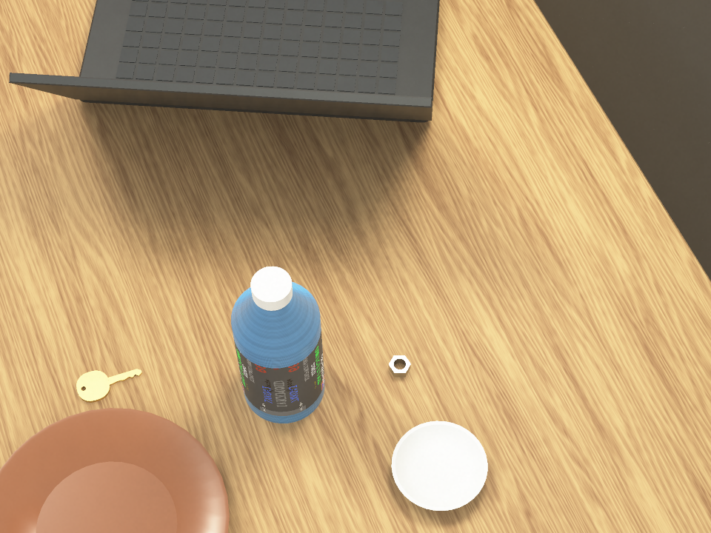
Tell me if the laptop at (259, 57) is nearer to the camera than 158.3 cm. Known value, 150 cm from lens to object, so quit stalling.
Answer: Yep
